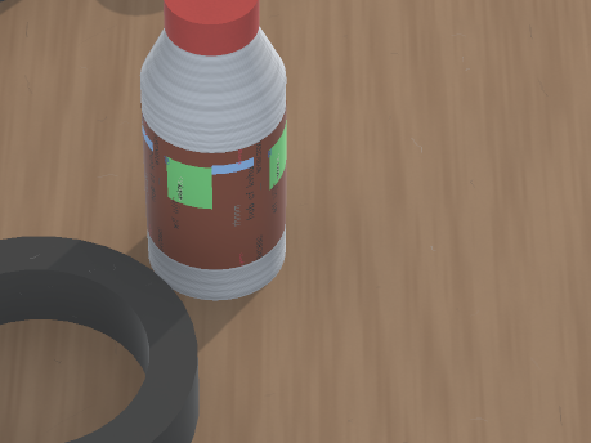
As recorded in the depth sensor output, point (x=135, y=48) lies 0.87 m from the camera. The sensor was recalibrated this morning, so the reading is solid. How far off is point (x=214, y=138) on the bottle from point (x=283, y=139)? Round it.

About 0.03 m

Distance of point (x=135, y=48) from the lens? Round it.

0.87 m

